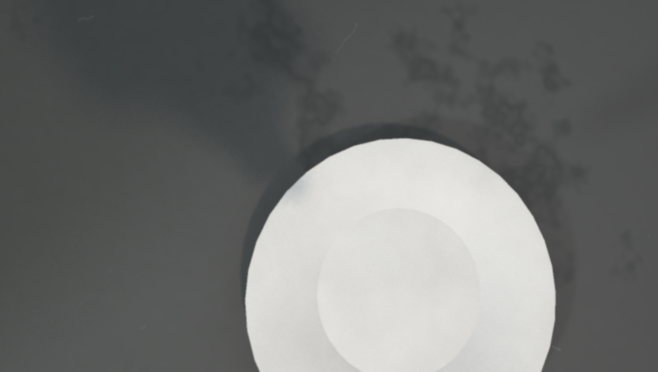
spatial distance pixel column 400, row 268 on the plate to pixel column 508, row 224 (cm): 5
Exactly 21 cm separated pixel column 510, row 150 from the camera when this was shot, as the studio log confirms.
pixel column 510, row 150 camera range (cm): 21
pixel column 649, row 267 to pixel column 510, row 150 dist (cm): 9
